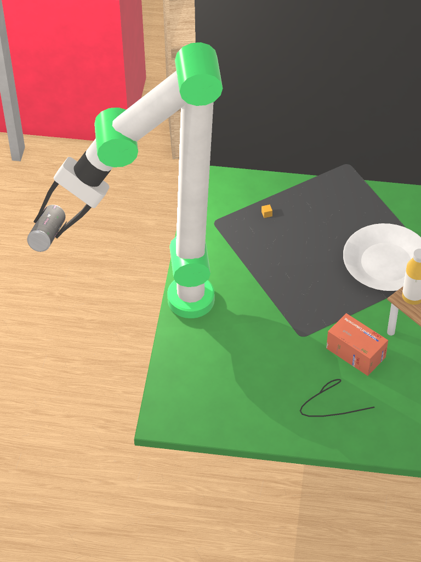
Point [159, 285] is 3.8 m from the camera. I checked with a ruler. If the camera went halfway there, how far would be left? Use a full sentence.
It works out to 1.9 m.
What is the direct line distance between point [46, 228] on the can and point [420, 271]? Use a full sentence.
The segment joining point [46, 228] on the can and point [420, 271] has a length of 0.7 m.
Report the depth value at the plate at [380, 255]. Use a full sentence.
The distance from the camera to the plate at [380, 255] is 3 m.
